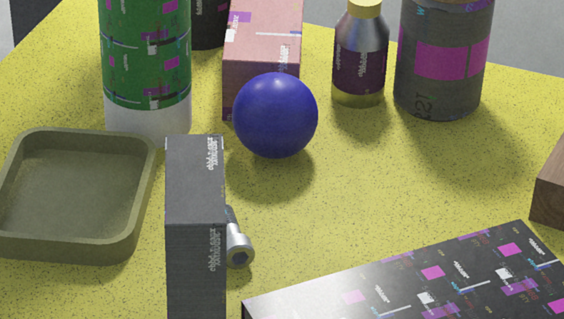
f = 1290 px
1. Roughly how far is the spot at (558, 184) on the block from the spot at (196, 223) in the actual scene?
357 mm
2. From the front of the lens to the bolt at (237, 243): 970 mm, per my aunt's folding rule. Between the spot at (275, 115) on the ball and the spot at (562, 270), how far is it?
259 mm
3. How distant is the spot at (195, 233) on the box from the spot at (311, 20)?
943 mm
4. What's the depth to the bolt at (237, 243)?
970 mm
